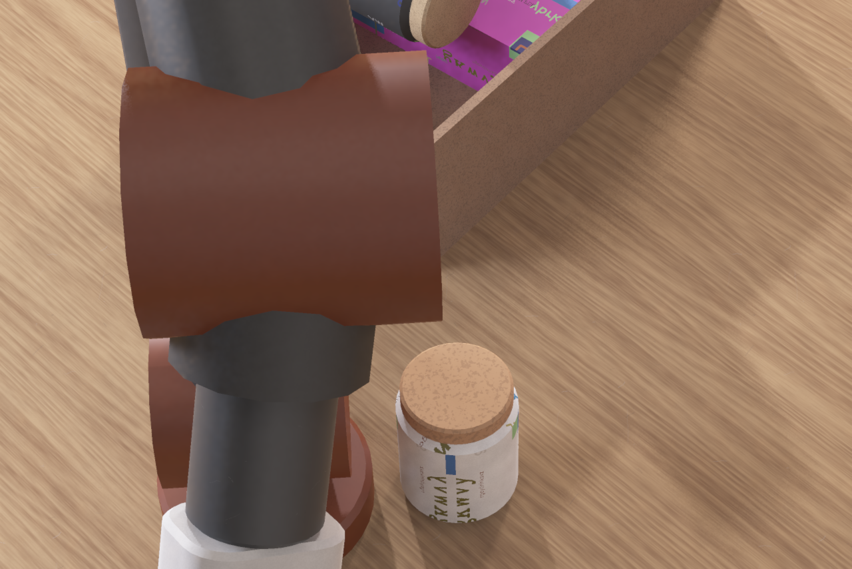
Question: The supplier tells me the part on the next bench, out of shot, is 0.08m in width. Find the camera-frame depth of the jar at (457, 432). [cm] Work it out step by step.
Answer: True span: about 7.6 cm
Opposite edges: (397, 432), (518, 432)
Apparent span = 518 - 397 = 121 px
Focal length: about 2070 px
Depth = focal length * true span / apparent span = 2070 * 7.6 / 121 = 130.0 cm
